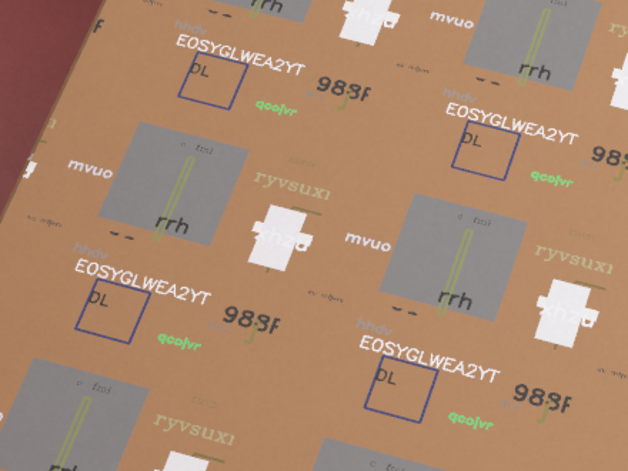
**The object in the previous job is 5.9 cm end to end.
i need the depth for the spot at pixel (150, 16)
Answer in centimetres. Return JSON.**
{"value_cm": 47}

